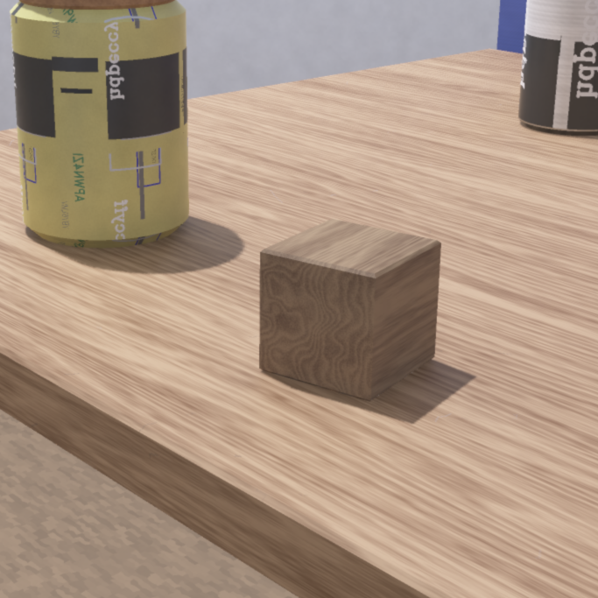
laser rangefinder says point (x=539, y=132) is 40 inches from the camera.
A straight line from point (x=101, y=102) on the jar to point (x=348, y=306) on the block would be 9 inches long.
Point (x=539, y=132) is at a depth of 40 inches.
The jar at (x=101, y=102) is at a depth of 27 inches.
